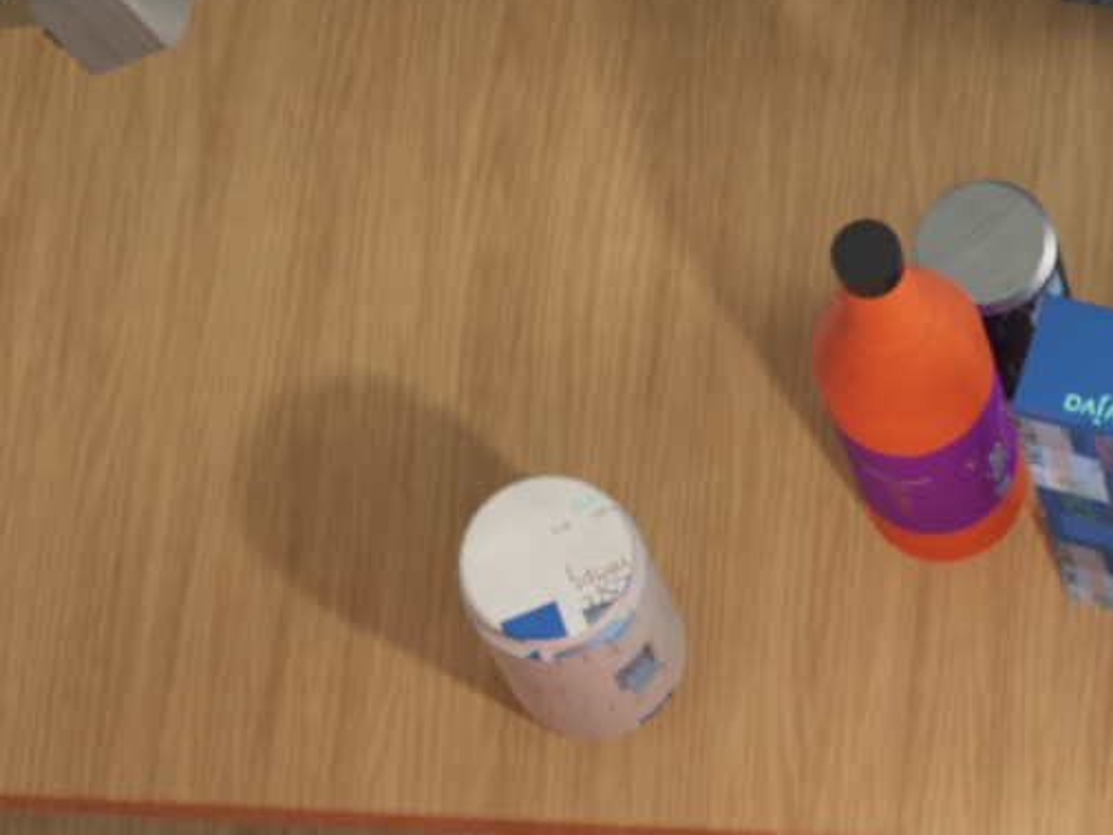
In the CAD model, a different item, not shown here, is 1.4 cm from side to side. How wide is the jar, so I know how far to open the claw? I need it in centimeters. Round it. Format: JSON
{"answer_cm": 8}
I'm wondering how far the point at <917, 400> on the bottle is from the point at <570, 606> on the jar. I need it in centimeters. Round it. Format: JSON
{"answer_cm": 18}
